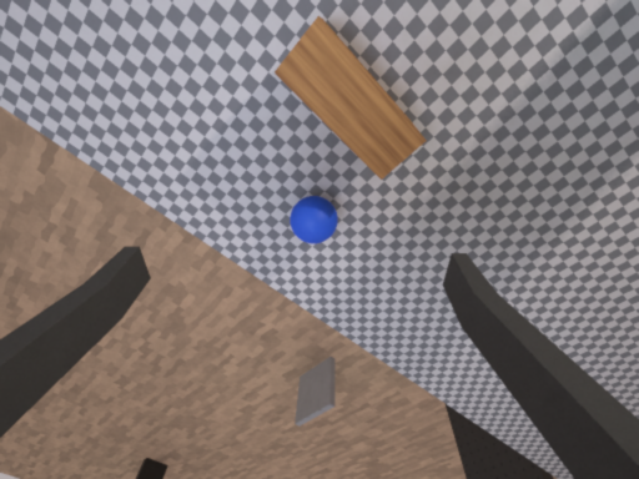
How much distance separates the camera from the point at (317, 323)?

Approx. 170.5 centimeters.

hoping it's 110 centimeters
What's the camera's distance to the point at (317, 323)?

Approx. 170.5 centimeters.

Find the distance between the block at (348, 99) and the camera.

Approx. 18.7 centimeters.

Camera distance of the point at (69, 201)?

Approx. 136.9 centimeters.

